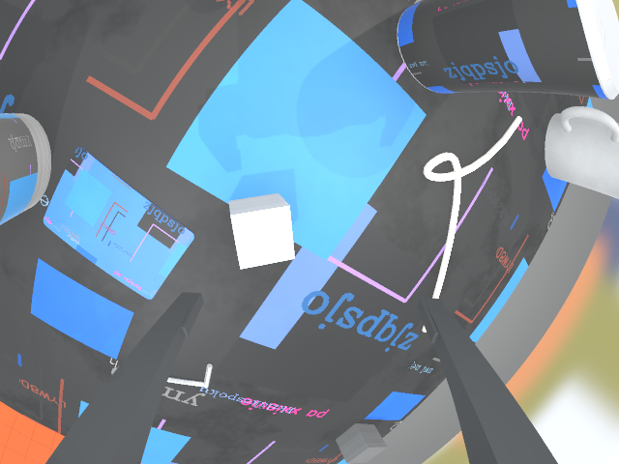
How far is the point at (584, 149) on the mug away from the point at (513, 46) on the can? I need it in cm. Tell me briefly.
Just about 21 centimetres.
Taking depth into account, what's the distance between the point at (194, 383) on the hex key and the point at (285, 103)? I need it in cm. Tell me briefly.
The distance is about 20.2 centimetres.
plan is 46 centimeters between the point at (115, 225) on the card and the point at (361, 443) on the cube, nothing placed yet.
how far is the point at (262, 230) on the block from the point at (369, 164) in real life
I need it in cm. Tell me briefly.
I get 8 centimetres.
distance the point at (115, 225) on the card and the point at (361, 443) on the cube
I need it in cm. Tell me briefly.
31.4 centimetres or so.
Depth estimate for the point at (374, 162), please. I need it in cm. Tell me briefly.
It's roughly 16.6 centimetres from the lens.
